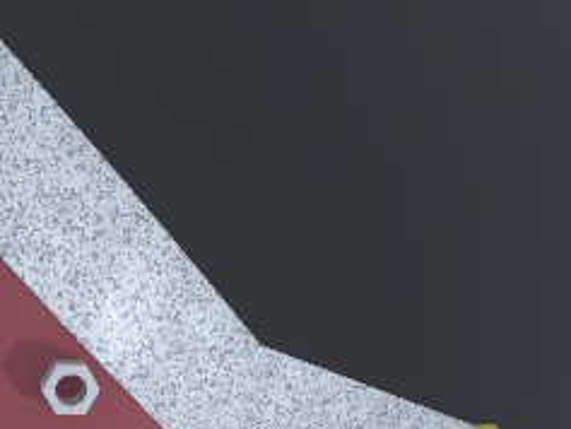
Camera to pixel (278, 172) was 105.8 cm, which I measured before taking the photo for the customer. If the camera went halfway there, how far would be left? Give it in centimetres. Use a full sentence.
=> Going by the figure you gave, it's 52.9 cm.
